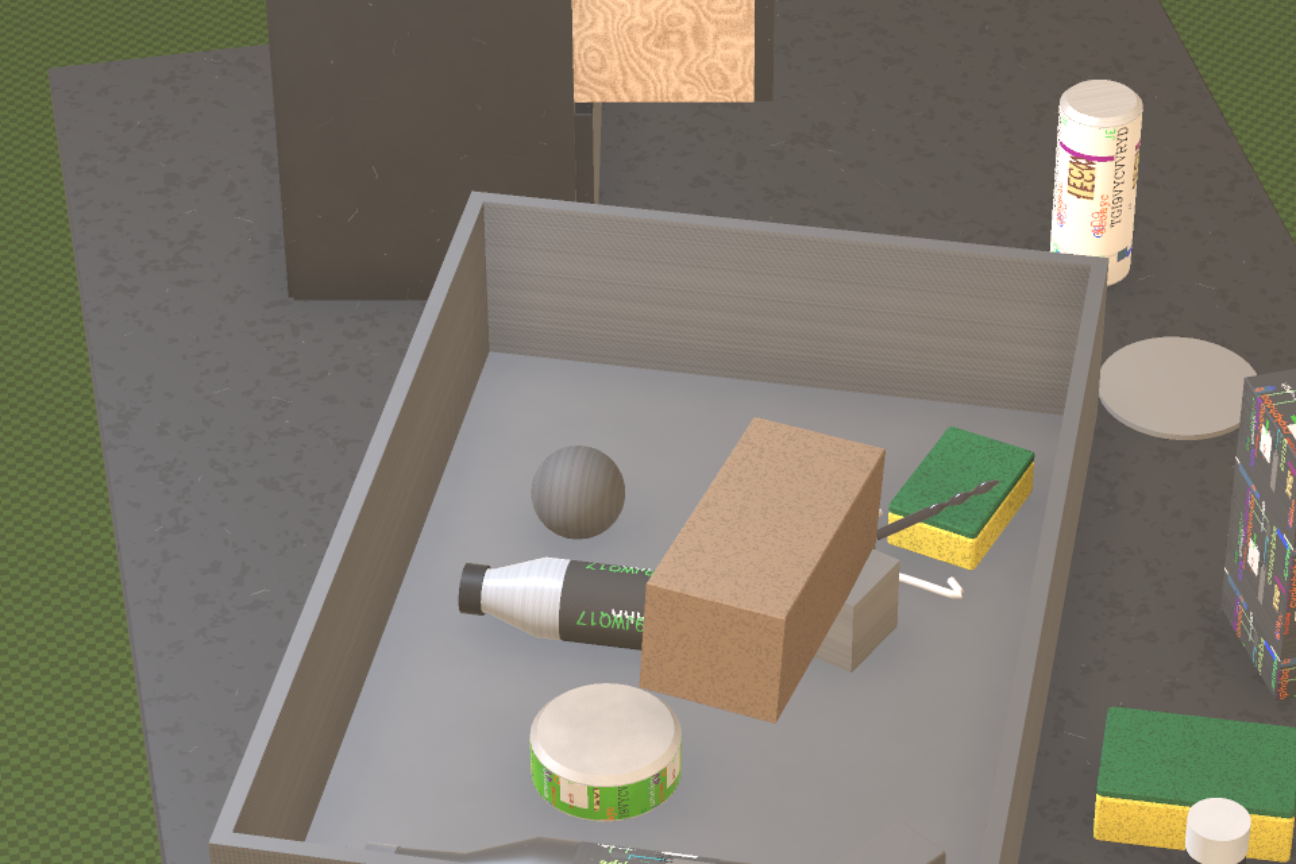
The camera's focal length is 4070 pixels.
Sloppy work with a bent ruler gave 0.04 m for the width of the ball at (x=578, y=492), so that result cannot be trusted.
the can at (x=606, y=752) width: 0.08 m
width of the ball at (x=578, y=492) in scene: 0.06 m
